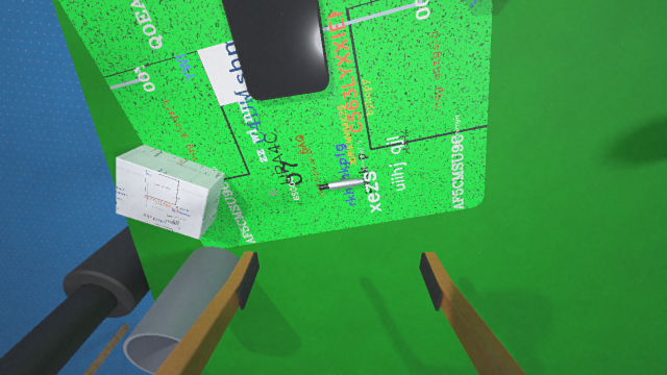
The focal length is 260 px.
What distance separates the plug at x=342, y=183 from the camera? 25.9cm.
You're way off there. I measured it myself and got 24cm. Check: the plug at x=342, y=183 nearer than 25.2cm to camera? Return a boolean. True
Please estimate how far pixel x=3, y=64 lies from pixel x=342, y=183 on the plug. 162.4cm.
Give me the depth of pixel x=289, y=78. 19.9cm.
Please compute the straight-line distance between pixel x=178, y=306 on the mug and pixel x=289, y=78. 21.4cm.
